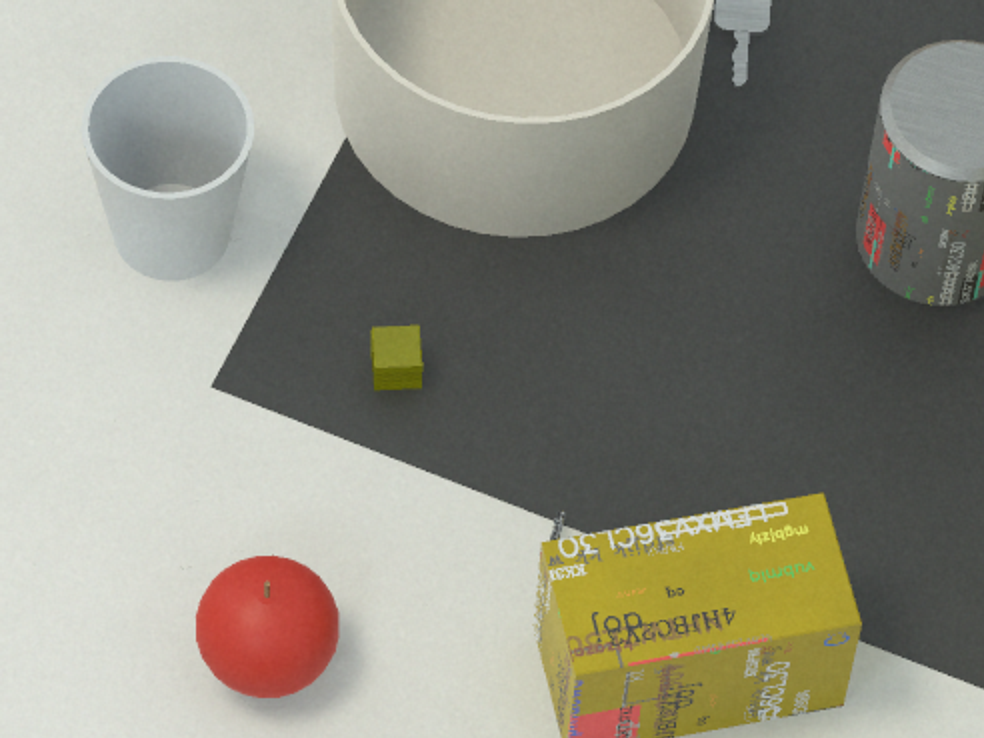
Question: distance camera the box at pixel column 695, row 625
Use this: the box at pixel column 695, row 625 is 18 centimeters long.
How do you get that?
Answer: Actual size = 18.0 cm (as stated)
Opposite edges: (540, 652), (853, 594)
Size in the image = sqrt((853 - 540)^2 + (652 - 594)^2) = 318 px
Focal length ≈ 4780 px
Depth = focal length * actual size / size in the image = 4780 * 18.0 / 318 = 270.6 cm
